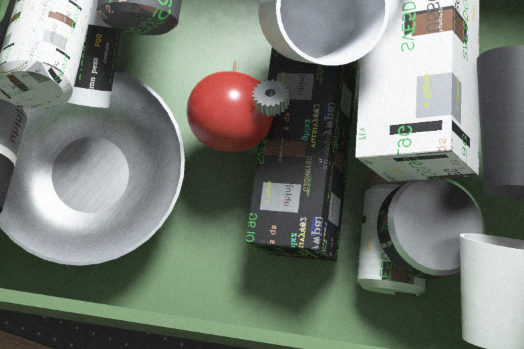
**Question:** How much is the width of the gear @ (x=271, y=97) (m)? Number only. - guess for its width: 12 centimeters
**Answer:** 0.03

